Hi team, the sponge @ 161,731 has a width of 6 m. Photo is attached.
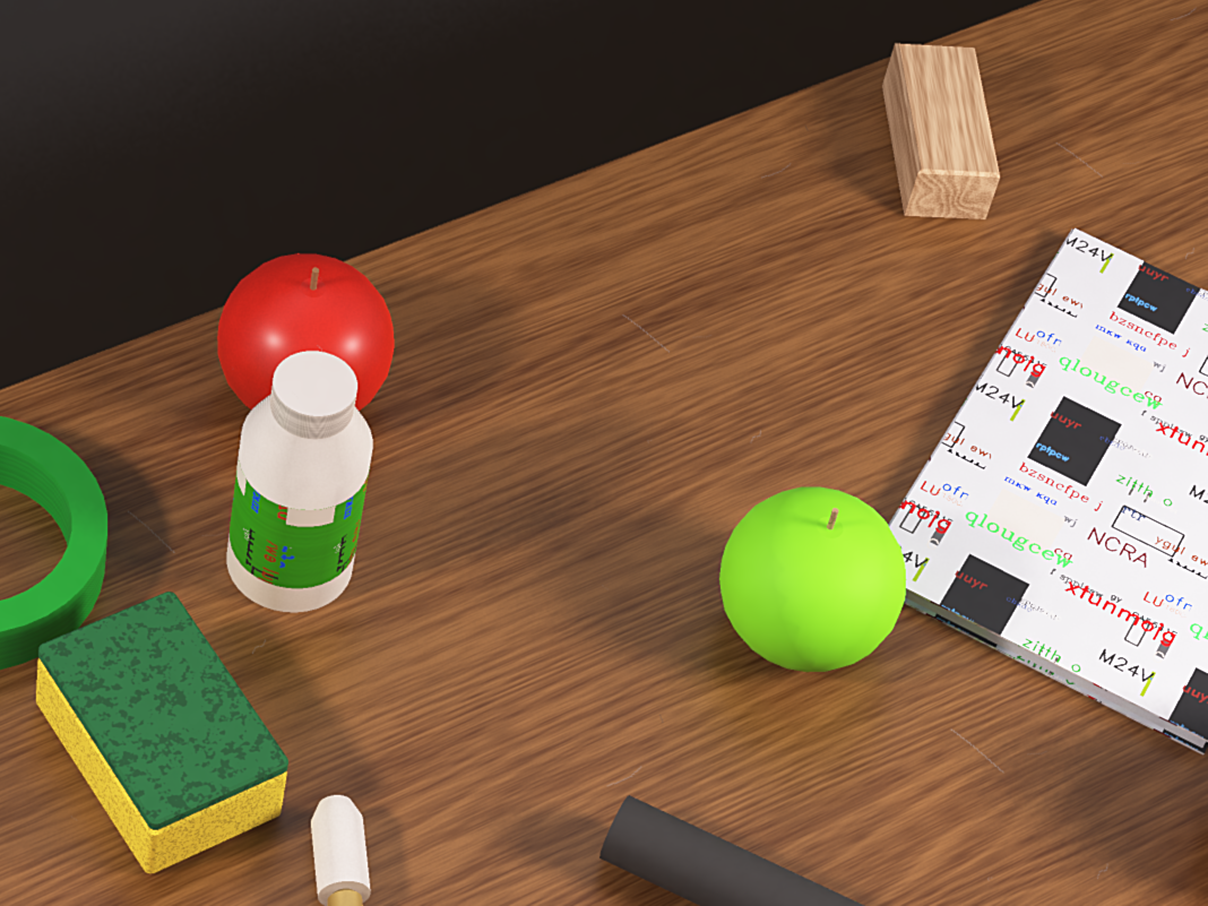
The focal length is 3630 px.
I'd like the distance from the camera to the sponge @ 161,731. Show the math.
6 m can't be right, so I'll go by the picture.
Real size ≈ 6.3 cm
Edge pixels: (84, 778), (235, 681)
Apparent size = √((235 − 84)² + (778 − 681)²) = 179 px
Depth = focal length × real size / apparent size = 3630 × 6.3 / 179 = 127.8 cm
